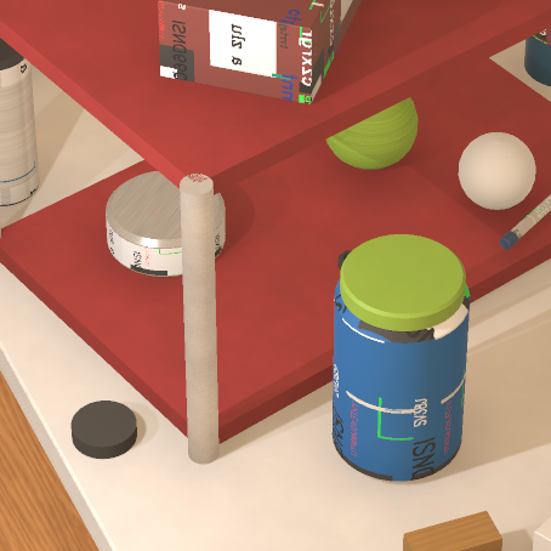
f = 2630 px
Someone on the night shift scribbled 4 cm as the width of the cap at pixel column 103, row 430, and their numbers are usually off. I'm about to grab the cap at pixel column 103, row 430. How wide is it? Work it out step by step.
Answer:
Distance ≈ 175.7 cm
Edge pixels: (72, 429), (136, 429)
Span in pixels = 136 - 72 = 64 px
Physical span = distance * span in pixels / focal length = 175.7 * 64 / 2630 = 4.3 cm
